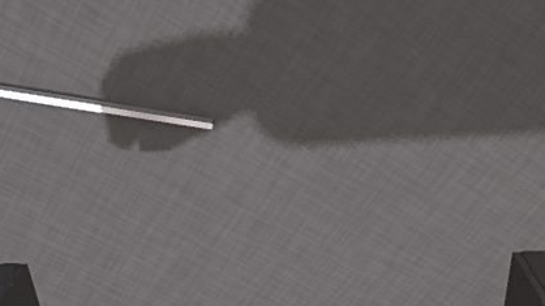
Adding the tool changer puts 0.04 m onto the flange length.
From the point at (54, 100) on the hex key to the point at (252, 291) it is 0.102 m.
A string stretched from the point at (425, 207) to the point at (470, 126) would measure 0.034 m.
